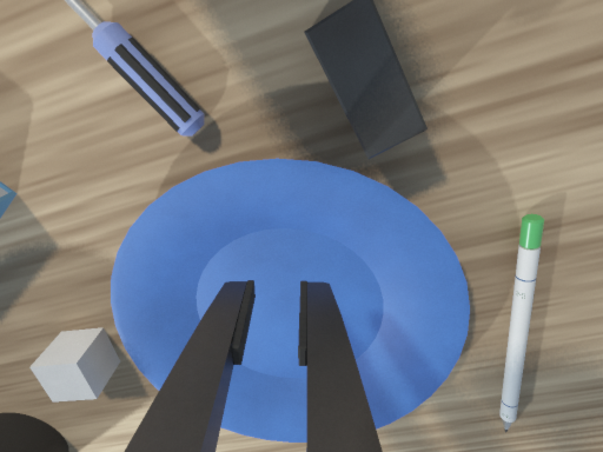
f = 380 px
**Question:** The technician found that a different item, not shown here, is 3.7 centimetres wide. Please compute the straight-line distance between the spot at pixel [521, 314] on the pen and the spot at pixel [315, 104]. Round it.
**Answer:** 14 centimetres

